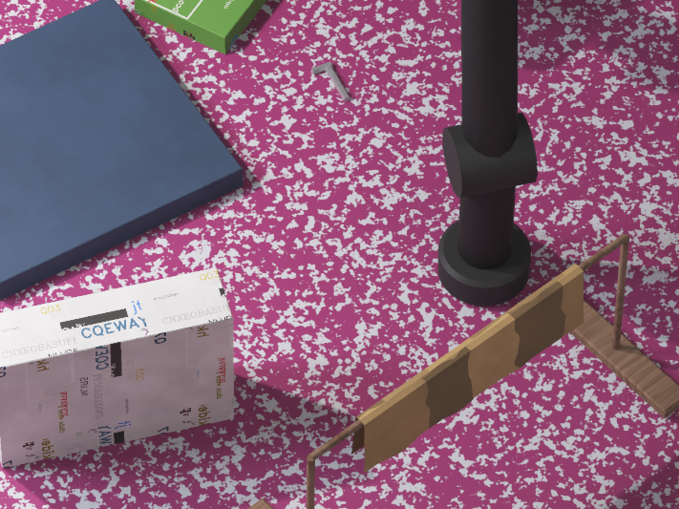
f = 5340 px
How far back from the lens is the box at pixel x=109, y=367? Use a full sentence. Along the camera's viewing axis, the box at pixel x=109, y=367 is 4.57 m out.
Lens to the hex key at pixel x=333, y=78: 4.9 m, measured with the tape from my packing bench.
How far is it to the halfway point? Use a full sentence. That comes to 2.45 m.
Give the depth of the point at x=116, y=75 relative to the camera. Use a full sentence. The camera sees the point at x=116, y=75 at a depth of 4.87 m.
